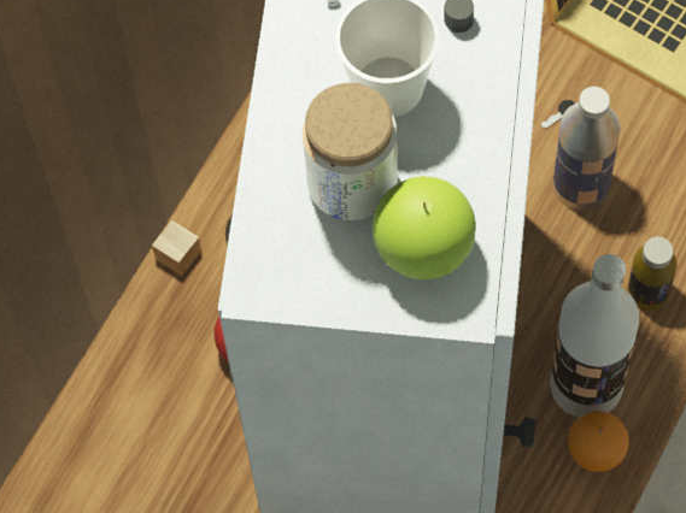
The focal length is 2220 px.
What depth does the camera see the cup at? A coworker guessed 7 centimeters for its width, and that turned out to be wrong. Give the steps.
Physical size ≈ 8.5 cm
Endpoints: (346, 10), (427, 76)
Size in the image = √((427 − 346)² + (76 − 10)²) = 104 px
Distance from the camera = focal length × physical size / size in the image = 2220 × 8.5 / 104 = 181.4 cm
